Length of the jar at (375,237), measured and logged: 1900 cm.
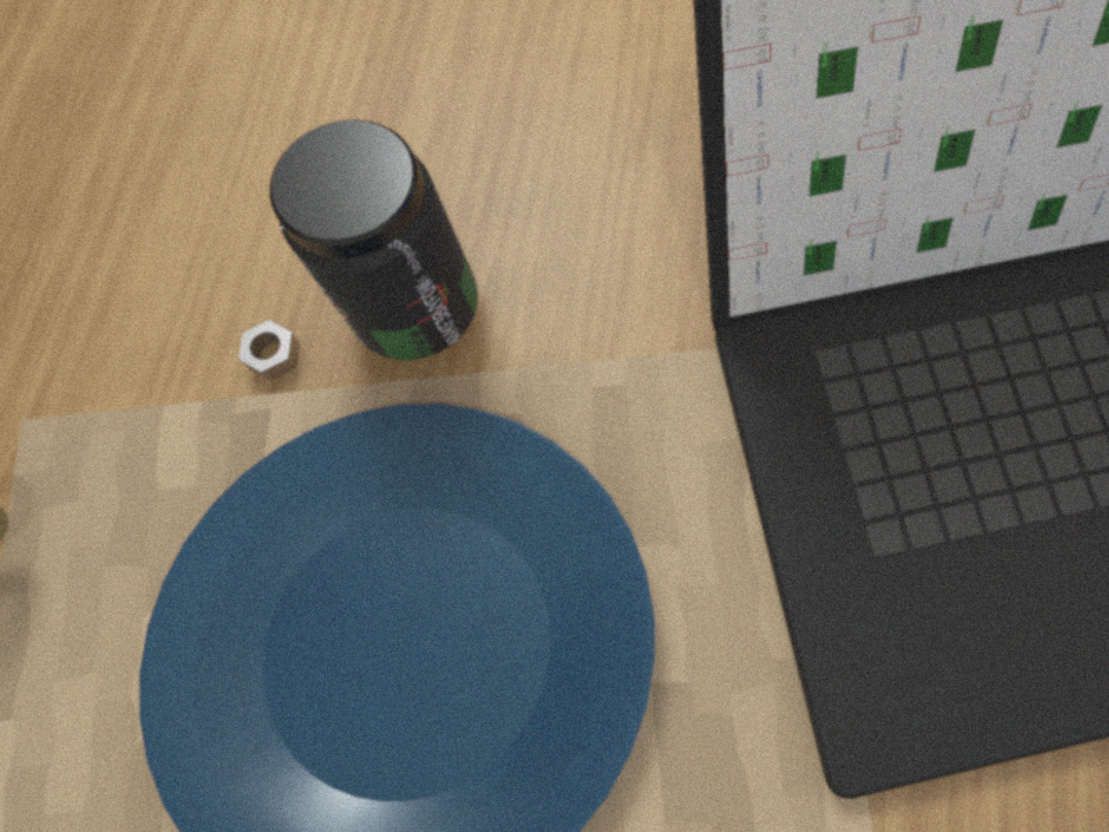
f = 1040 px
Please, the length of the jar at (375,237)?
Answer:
I think there's been a mix-up: it looks like 13.1 cm, not 1900 cm.
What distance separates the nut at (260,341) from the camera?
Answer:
The nut at (260,341) sits about 55.6 cm away.
